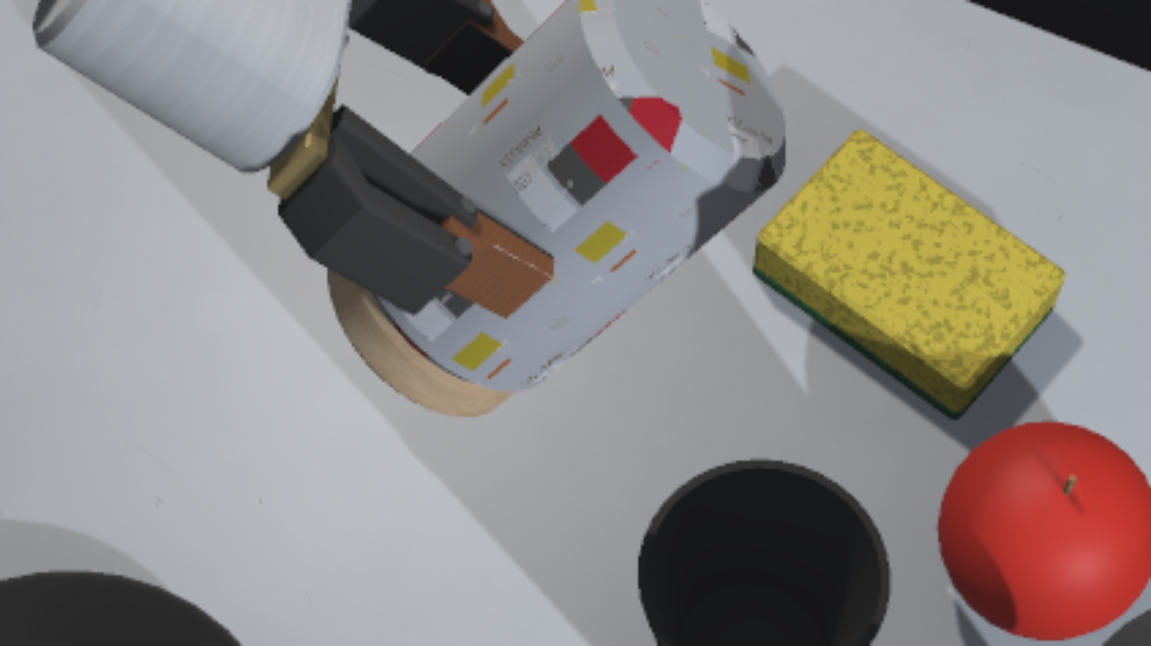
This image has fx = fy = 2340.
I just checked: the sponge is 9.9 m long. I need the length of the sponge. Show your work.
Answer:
9.9 m can't be right, so I'll go by the picture.
Depth ≈ 83.9 cm
Opposite edges: (797, 191), (1017, 352)
Span in pixels = √((1017 − 797)² + (352 − 191)²) = 273 px
True span = depth × span in pixels / focal length = 83.9 × 273 / 2340 = 9.8 cm
